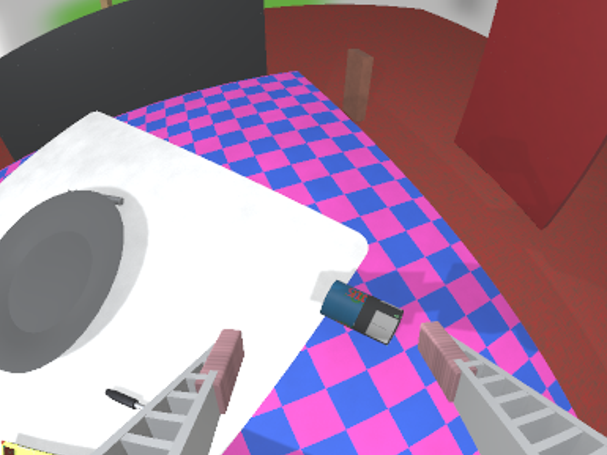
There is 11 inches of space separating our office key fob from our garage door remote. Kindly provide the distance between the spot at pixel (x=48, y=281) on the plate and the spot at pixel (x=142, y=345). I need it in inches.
5 inches
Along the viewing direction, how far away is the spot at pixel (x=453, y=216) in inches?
44.4 inches
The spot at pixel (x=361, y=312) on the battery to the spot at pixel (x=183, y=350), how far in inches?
4.8 inches
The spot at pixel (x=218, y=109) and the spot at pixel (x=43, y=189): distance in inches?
10.3 inches
